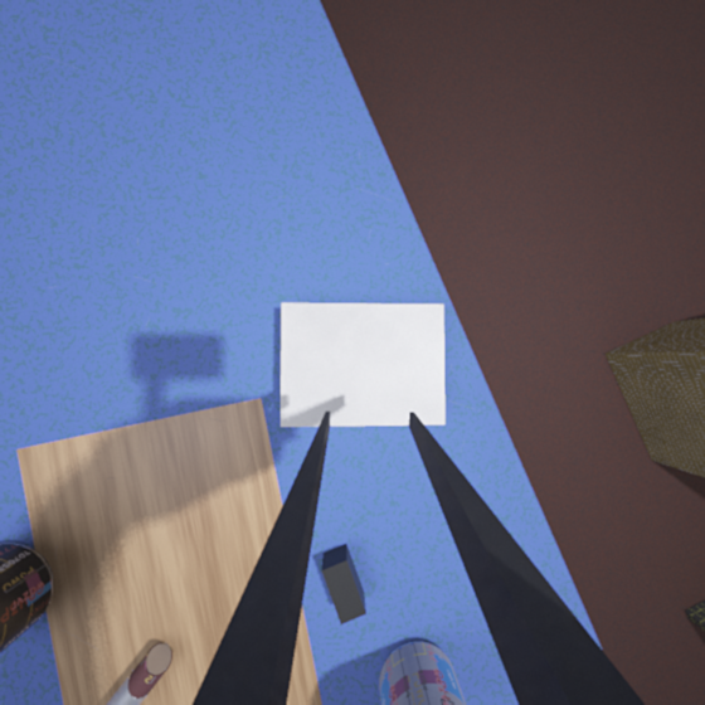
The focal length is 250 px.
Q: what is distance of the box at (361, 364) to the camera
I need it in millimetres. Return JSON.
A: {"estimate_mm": 206}
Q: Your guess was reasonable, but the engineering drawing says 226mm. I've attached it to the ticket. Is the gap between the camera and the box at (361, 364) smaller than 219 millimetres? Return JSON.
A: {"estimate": false}
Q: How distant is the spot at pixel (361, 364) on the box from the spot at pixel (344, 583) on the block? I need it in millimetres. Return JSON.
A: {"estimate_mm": 195}
